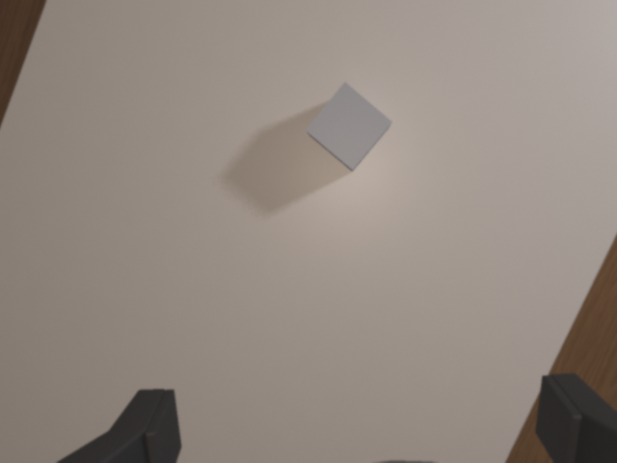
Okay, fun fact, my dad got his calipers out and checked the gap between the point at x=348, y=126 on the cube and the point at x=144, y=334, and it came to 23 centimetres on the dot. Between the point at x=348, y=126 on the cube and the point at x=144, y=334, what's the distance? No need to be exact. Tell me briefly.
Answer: 23 centimetres, as you mentioned.
